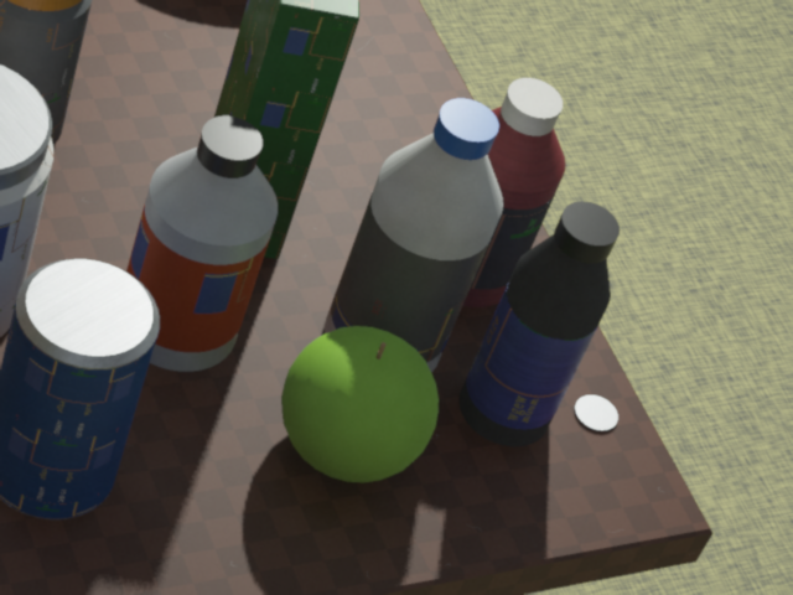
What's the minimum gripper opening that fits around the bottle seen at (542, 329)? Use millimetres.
50
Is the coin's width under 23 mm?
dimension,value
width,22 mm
Yes
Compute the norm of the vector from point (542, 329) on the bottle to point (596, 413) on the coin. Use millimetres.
105
